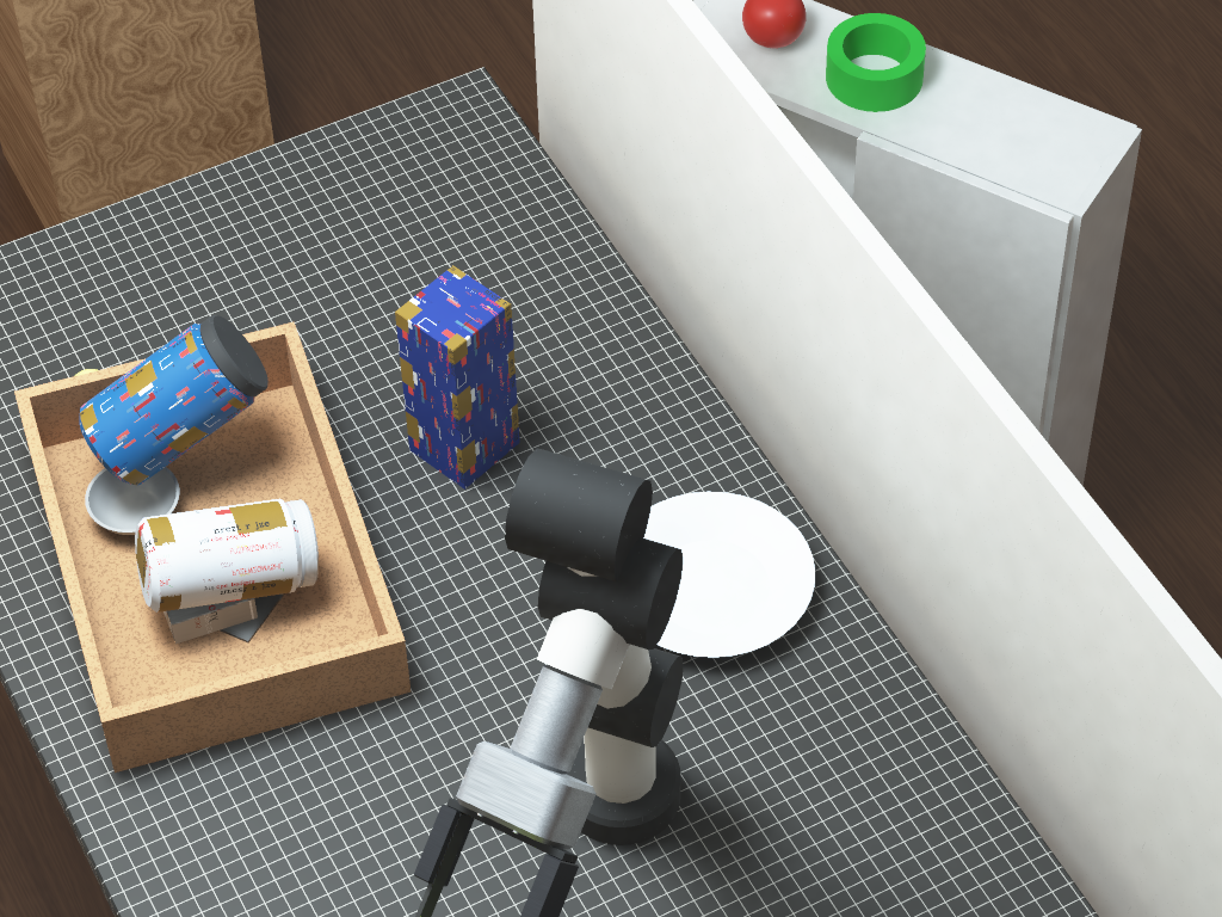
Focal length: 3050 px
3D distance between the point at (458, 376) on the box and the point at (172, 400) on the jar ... 0.8 ft
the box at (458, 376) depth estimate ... 8.7 ft
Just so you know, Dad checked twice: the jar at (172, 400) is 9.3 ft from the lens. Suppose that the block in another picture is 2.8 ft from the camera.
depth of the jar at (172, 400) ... 9.3 ft
